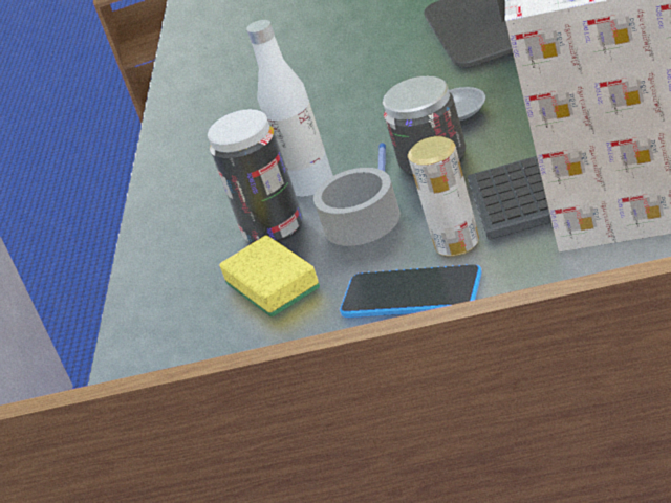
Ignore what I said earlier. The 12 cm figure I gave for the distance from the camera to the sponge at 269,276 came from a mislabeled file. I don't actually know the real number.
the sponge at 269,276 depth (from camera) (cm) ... 170
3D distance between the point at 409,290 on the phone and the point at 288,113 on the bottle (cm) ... 31
